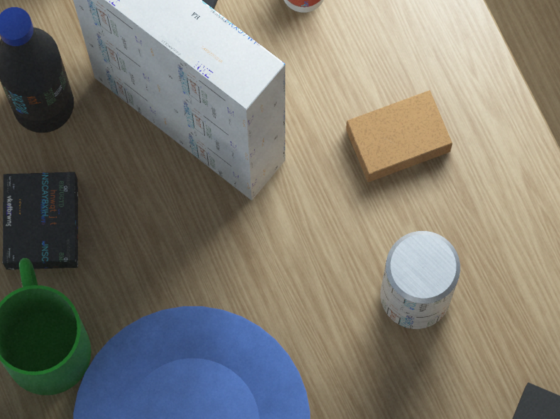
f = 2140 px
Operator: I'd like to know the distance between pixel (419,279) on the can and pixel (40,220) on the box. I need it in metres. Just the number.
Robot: 0.37
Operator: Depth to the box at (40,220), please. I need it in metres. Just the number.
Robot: 2
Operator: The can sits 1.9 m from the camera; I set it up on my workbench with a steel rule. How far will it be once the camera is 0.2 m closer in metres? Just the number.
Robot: 1.7
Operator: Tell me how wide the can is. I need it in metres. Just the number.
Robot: 0.06
